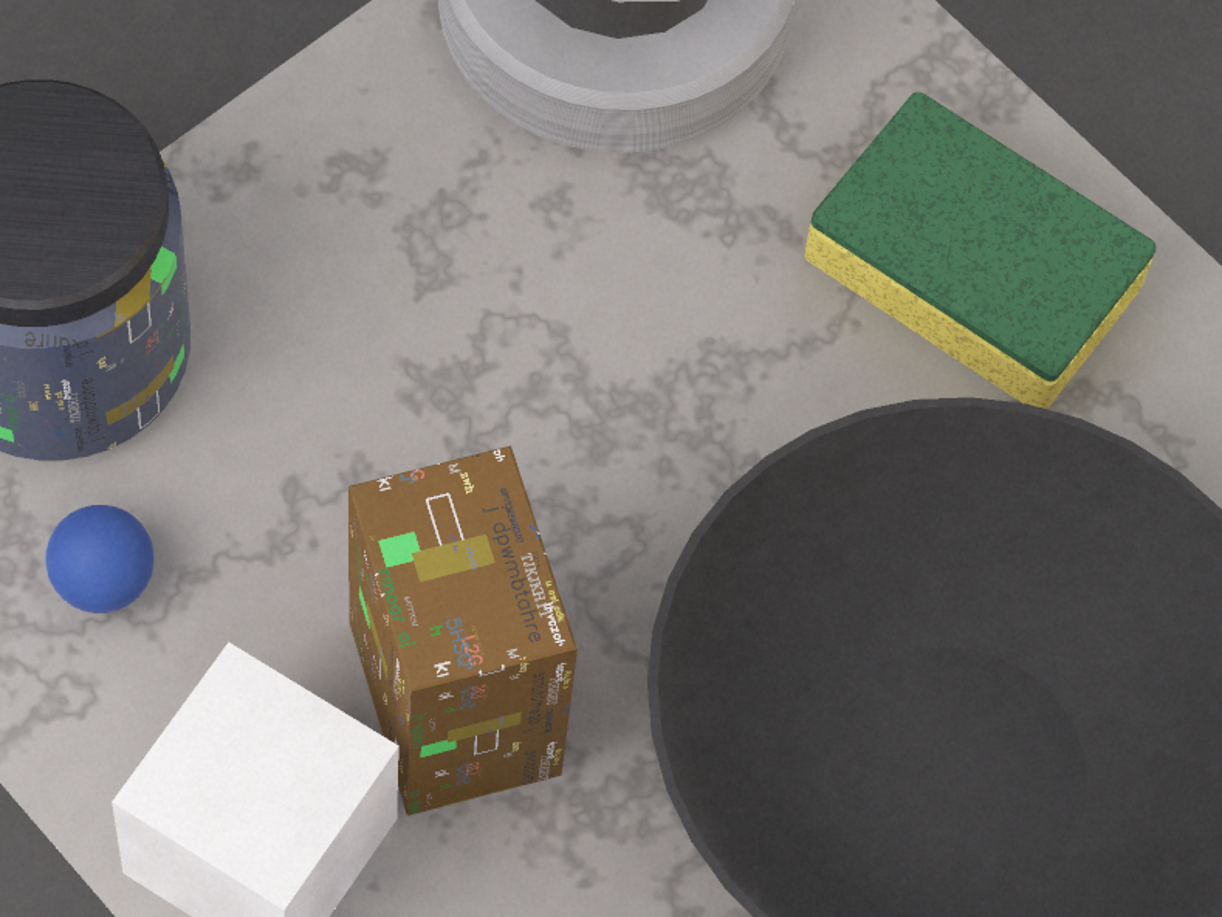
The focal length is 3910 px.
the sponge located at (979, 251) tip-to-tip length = 0.096 m
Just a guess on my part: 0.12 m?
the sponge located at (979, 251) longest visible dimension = 0.096 m
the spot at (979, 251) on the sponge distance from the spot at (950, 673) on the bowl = 0.136 m
